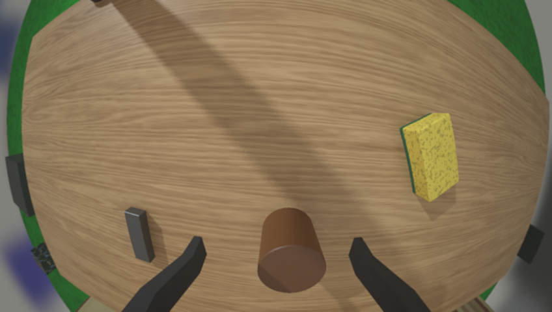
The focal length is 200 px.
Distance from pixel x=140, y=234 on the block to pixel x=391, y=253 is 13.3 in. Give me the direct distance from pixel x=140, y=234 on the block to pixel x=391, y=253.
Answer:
13.3 in
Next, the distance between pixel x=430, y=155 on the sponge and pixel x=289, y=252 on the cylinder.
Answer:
Approximately 6.6 in
